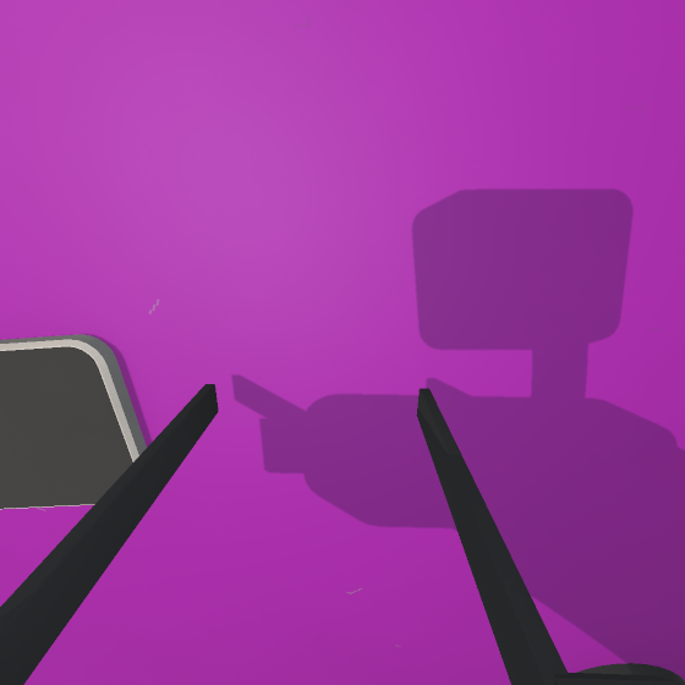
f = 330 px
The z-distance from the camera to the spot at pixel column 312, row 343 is 0.116m.
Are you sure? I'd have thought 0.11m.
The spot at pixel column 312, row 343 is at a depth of 0.116m.
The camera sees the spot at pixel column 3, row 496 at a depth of 0.131m.
